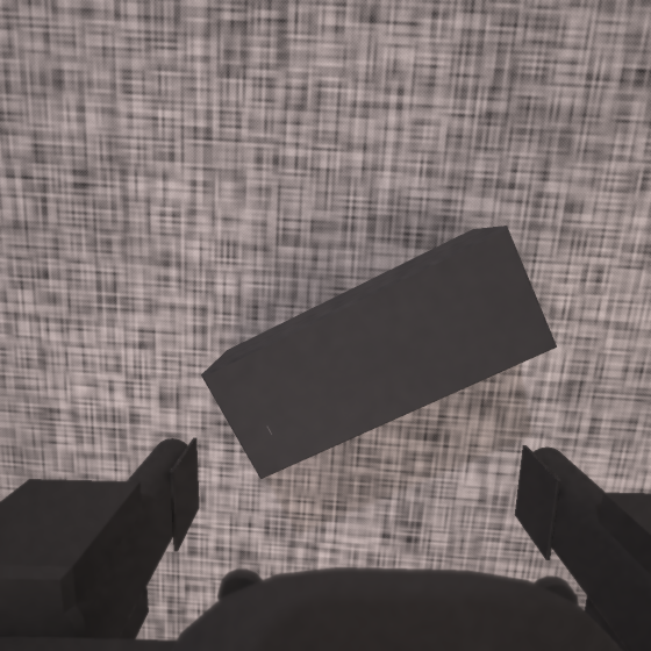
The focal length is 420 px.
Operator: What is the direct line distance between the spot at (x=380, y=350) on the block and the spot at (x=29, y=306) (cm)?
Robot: Around 15 cm.
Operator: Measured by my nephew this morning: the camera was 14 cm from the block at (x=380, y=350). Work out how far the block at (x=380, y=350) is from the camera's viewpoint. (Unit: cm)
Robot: The depth is 14 cm.
